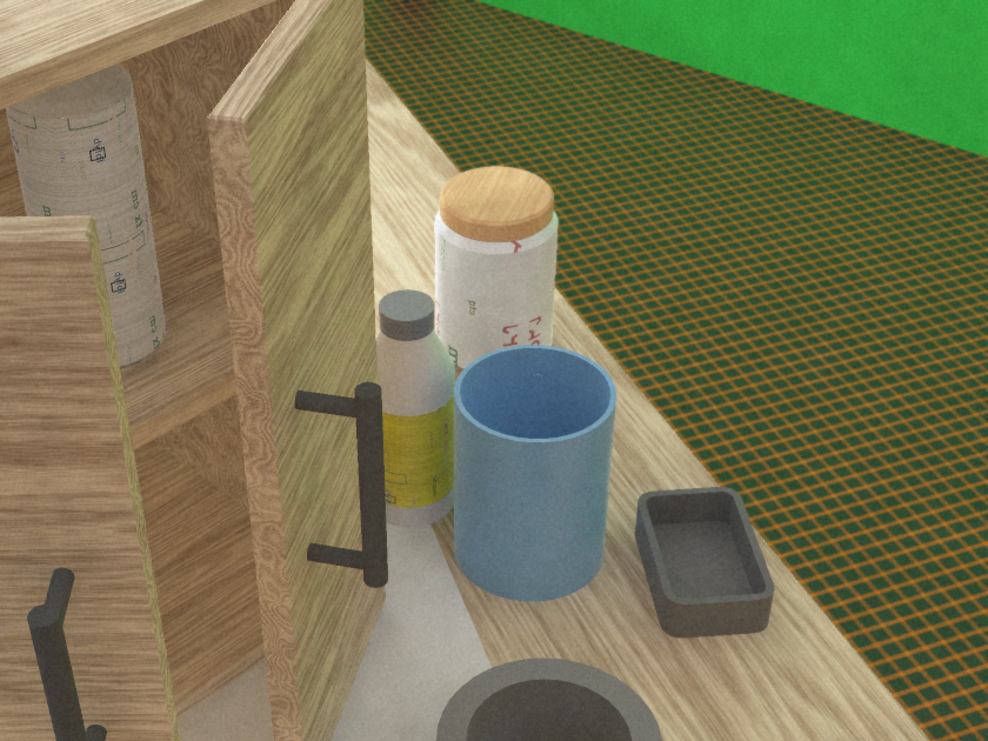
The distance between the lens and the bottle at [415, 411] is 0.87 metres.
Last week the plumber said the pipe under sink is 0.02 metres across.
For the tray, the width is 0.06 metres.
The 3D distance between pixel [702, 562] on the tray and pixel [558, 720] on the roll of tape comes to 0.16 metres.
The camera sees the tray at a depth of 0.89 metres.
